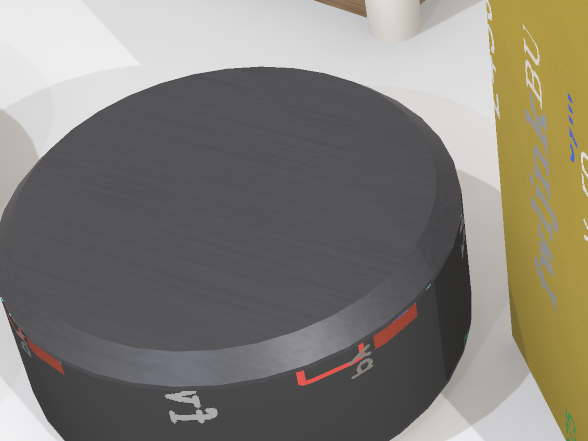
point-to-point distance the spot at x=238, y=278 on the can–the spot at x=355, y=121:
4.5 cm
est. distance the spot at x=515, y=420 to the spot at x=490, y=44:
7.1 cm
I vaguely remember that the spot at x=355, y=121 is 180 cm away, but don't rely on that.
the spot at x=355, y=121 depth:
31.7 cm
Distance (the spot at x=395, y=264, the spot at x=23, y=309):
6.4 cm
